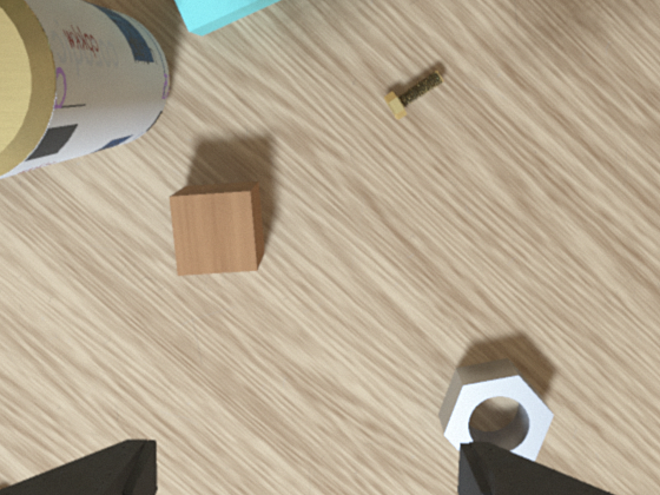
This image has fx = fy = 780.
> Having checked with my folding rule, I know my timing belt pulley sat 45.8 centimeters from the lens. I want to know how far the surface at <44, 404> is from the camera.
33.7 centimeters
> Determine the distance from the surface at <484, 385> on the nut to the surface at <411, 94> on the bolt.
11.9 centimeters
